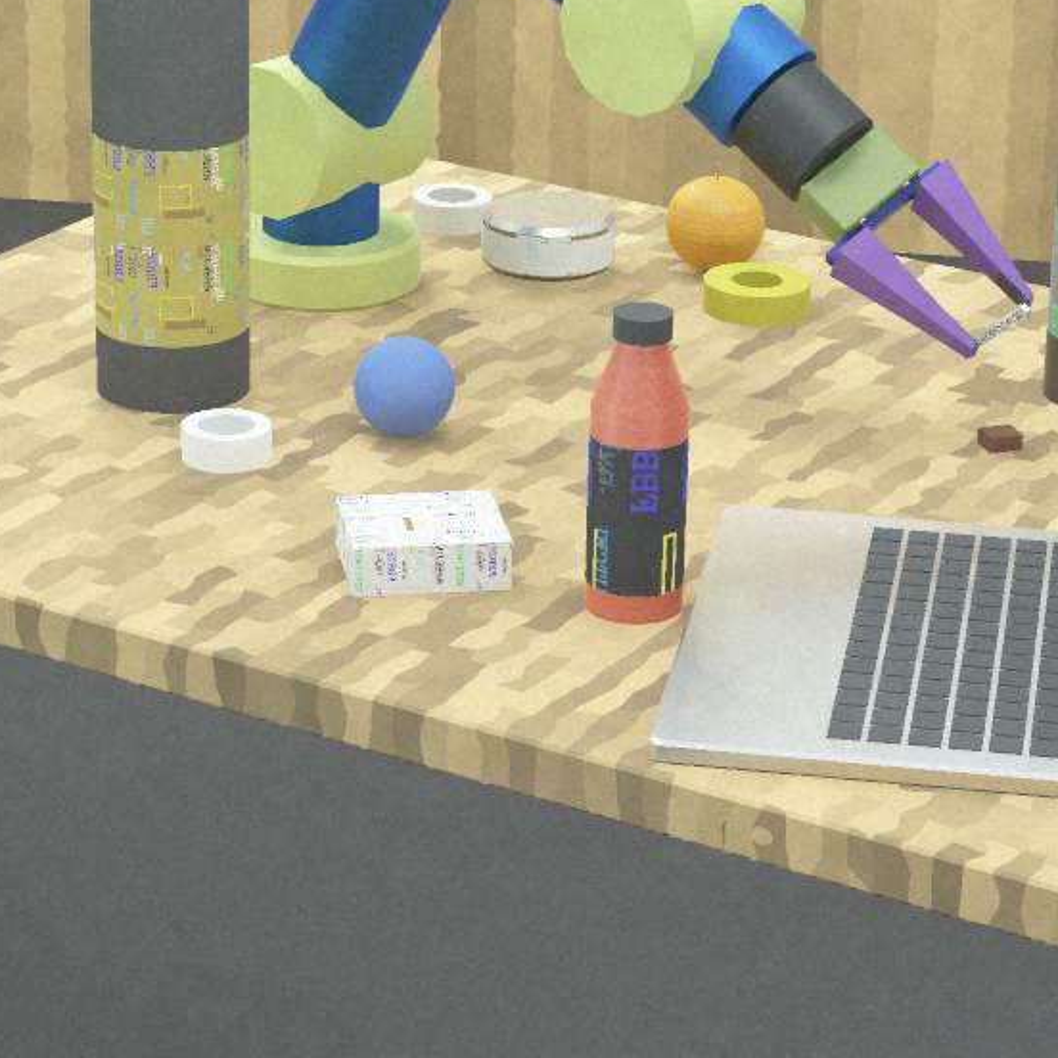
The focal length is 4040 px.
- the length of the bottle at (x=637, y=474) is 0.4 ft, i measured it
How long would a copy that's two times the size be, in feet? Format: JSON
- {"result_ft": 0.8}
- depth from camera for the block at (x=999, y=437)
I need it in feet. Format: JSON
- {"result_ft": 5.5}
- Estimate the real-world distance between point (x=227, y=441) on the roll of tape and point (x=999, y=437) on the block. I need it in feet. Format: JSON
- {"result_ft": 1.1}
